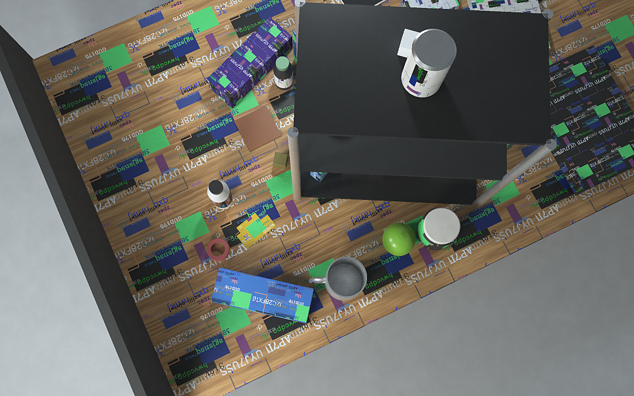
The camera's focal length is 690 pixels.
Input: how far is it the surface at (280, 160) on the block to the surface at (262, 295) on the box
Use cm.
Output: 31.6 centimetres.
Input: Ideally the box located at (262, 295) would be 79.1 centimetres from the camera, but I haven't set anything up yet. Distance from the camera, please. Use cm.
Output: 149.4 centimetres.
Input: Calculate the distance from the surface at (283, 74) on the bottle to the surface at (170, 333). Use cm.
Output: 63.8 centimetres.
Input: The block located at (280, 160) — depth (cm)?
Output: 159.8 centimetres.
